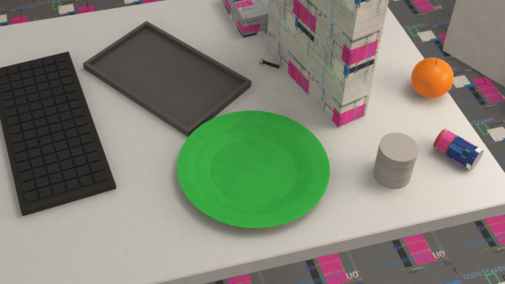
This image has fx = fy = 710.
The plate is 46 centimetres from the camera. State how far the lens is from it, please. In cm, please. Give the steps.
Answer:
Distance = 46.0 cm (as stated)
No estimate is needed, so the answer is 46.0 cm.
